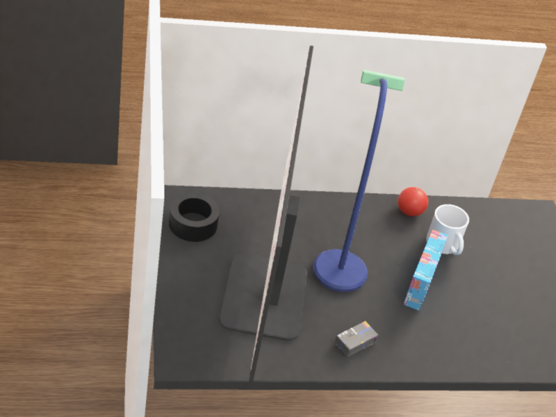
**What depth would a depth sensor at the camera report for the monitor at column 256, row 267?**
220 cm.

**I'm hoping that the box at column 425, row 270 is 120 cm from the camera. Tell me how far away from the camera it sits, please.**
215 cm.

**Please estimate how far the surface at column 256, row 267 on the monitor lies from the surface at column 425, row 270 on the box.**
37 cm.

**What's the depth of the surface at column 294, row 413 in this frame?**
290 cm.

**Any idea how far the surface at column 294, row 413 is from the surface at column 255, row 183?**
68 cm.

